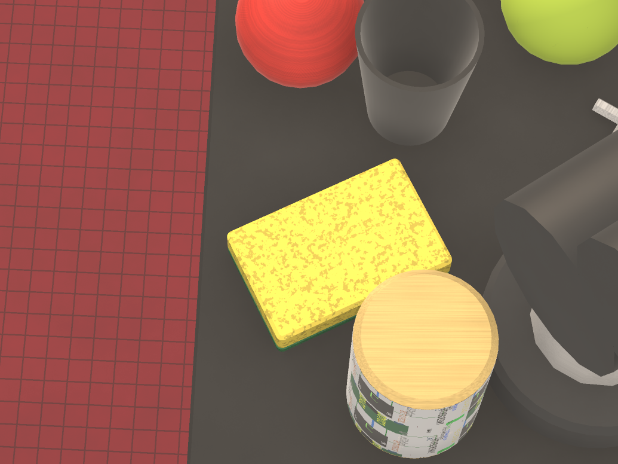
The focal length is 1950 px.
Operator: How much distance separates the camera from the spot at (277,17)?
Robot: About 1094 mm.
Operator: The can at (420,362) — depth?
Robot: About 979 mm.
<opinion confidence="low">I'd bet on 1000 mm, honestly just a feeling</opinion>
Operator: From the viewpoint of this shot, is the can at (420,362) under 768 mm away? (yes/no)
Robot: No.
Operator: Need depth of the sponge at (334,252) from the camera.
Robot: About 1090 mm.
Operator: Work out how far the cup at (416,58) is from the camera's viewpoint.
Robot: About 1139 mm.
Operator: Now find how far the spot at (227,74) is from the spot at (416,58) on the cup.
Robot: About 112 mm.
